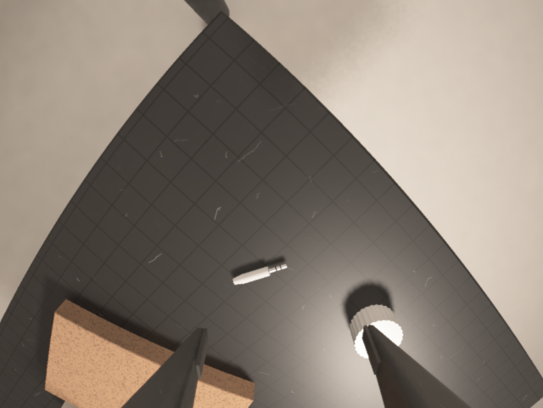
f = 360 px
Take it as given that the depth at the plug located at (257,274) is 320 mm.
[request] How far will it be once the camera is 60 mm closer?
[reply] 260 mm
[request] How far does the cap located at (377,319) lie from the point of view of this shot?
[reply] approximately 317 mm
